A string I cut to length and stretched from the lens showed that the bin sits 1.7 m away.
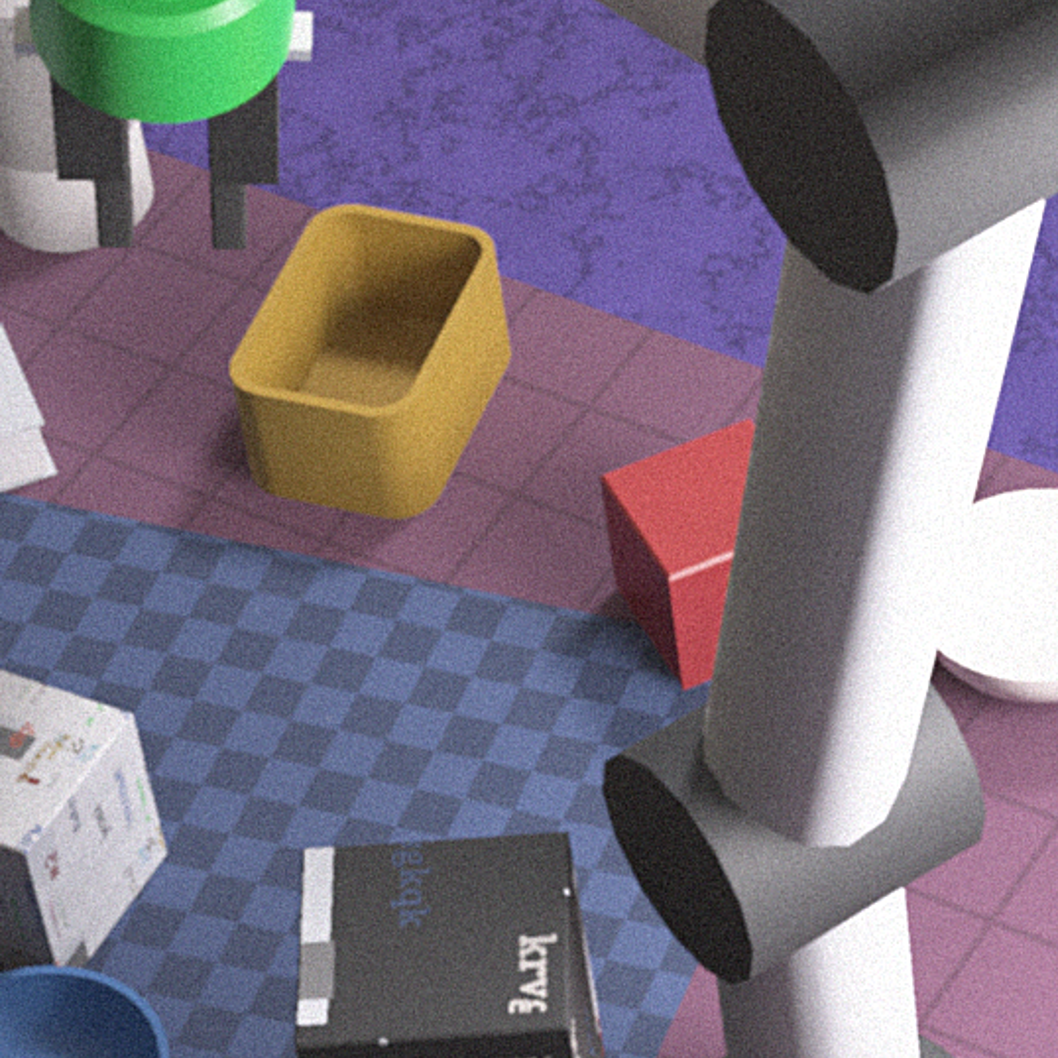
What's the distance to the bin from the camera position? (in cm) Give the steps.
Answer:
Distance from the camera = 170.0 cm (given)
Answer: 170.0 cm
